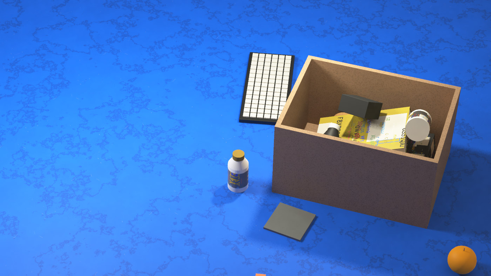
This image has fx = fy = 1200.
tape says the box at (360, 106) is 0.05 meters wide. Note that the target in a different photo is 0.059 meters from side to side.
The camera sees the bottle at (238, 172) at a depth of 3.09 meters.
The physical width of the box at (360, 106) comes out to 0.05 meters.
